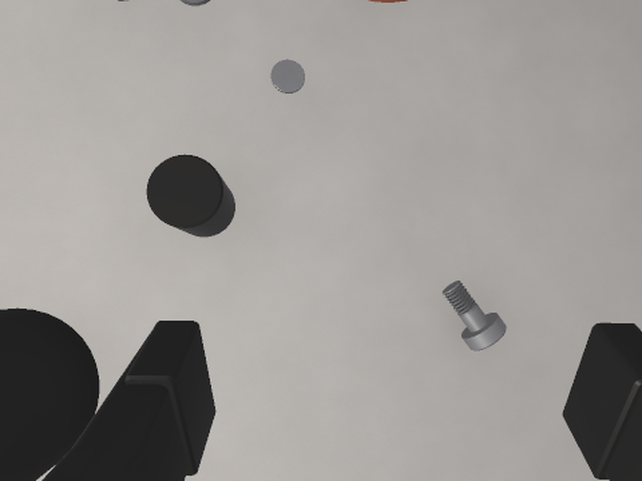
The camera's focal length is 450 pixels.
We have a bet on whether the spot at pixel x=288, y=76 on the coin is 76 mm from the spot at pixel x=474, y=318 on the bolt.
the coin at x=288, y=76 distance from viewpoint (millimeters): 250
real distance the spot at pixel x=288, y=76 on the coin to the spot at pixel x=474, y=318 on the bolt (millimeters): 166
